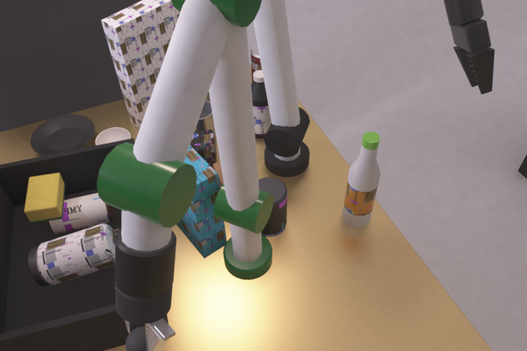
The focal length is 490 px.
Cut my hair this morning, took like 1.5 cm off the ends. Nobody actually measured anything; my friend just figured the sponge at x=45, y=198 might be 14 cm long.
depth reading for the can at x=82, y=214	99 cm
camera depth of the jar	82 cm
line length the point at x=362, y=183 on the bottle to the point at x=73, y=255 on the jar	53 cm
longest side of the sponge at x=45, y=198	10 cm
